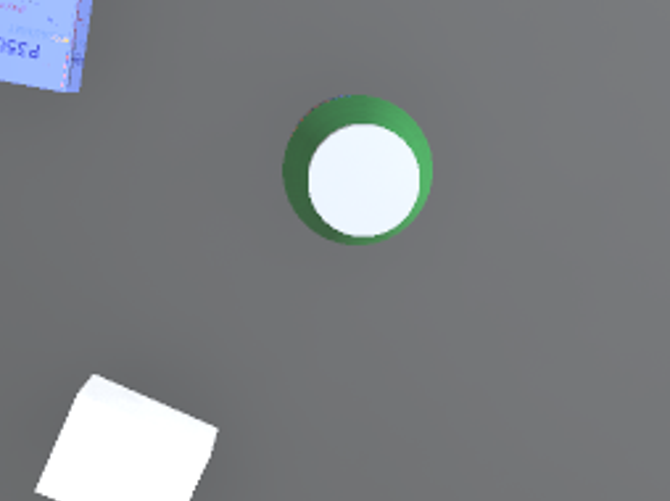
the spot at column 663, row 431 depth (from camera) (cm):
40.6
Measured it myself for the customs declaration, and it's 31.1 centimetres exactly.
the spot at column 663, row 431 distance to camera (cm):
31.1
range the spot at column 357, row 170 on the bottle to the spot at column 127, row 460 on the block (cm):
12.9
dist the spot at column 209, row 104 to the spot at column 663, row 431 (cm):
17.1
